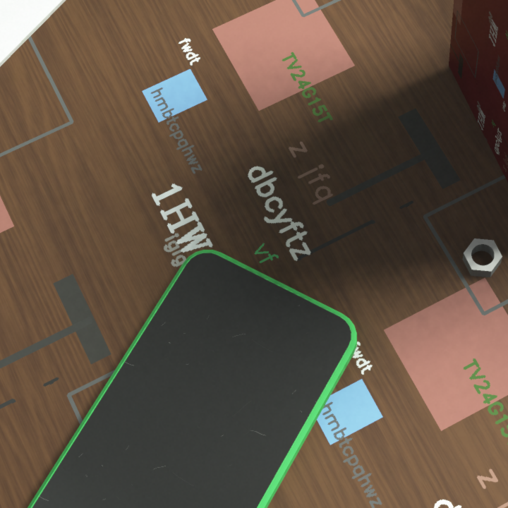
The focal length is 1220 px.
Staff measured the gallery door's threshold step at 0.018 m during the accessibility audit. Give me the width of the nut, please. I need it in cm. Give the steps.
Distance ≈ 46.2 cm
Edges: (463, 256), (501, 259)
Size in the image = sqrt((501 - 463)^2 + (259 - 256)^2) = 38 px
Real size = distance * size in the image / focal length = 46.2 * 38 / 1220 = 1.4 cm
